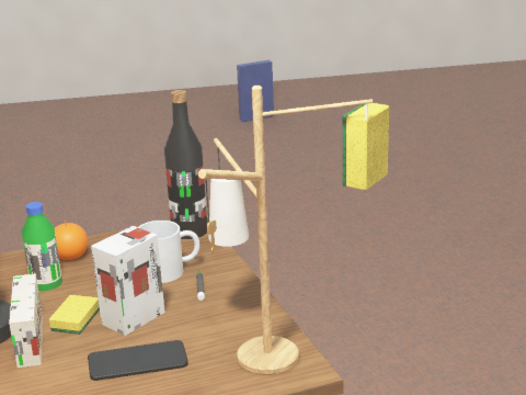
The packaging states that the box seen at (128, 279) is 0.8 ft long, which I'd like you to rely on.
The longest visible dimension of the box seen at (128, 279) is 0.8 ft.
